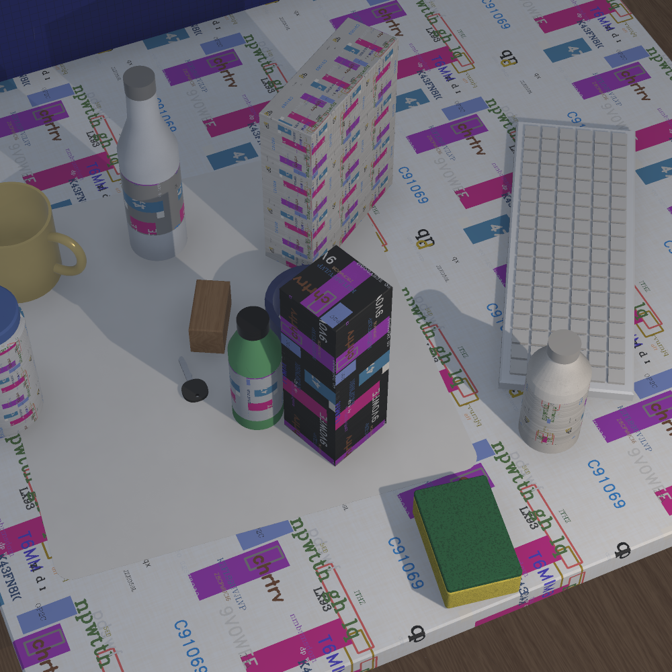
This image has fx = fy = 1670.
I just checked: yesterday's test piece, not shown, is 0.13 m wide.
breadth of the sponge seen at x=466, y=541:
0.07 m.
